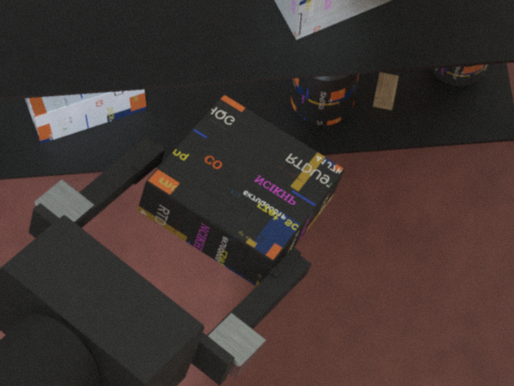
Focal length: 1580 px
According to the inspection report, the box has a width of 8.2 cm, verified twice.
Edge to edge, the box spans 8.2 cm.
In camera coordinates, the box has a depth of 82.8 cm.
